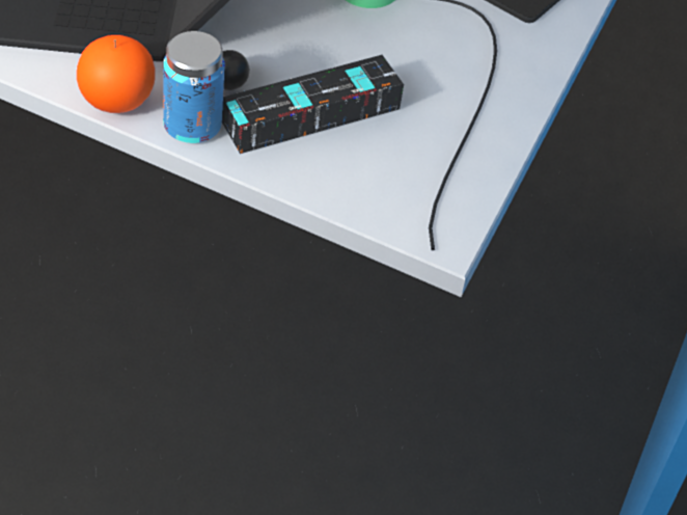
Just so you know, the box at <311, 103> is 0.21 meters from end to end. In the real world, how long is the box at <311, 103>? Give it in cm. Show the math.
Physical size = 21.0 cm (your figure)
Answer: 21.0 cm
